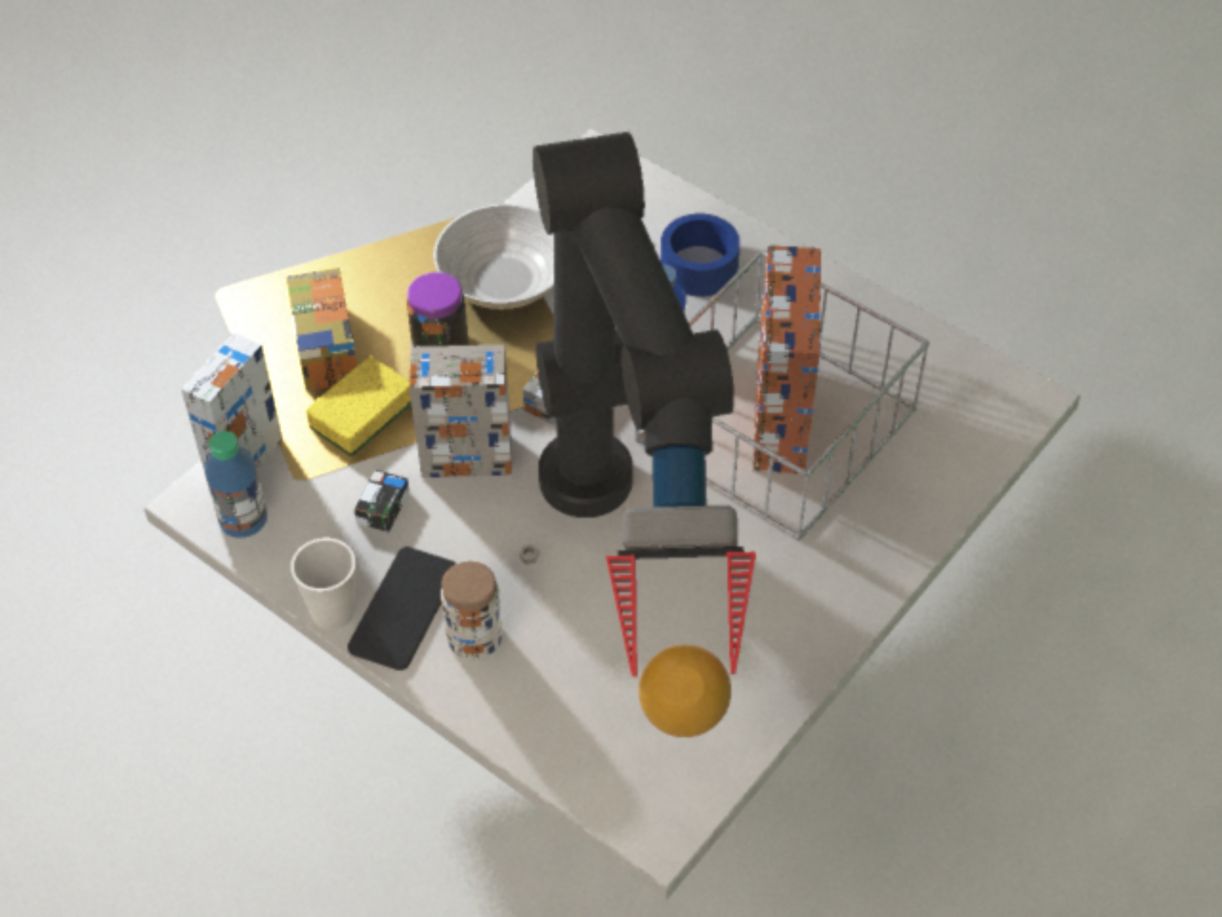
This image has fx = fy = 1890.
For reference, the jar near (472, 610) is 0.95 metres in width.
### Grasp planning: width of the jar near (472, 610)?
Roughly 0.06 metres. The 0.95 metres figure must have the wrong number or unit.

